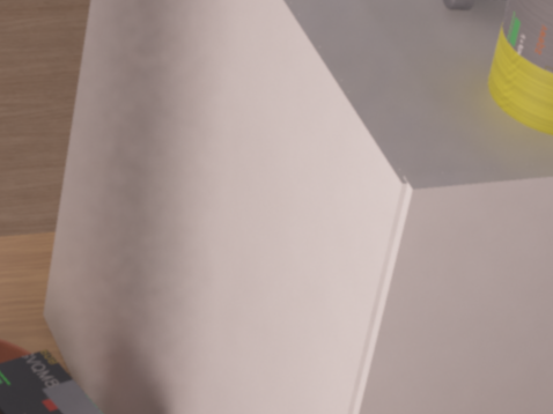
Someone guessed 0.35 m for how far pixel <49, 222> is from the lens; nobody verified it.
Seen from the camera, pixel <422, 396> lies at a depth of 1.67 m.
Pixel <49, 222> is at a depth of 3.58 m.
